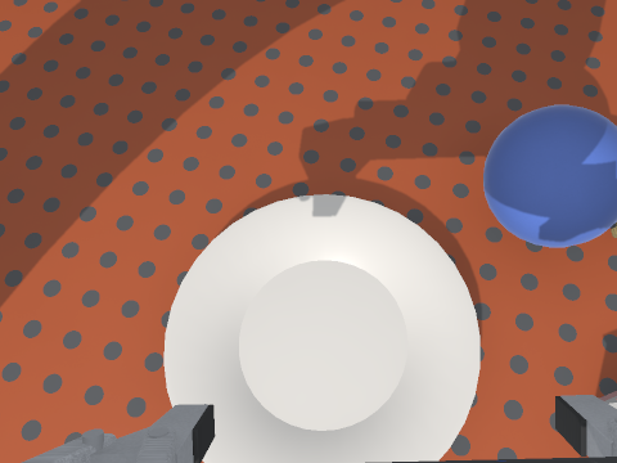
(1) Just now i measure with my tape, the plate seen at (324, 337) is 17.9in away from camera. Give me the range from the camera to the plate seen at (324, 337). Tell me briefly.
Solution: The depth of the plate seen at (324, 337) is 17.9in.
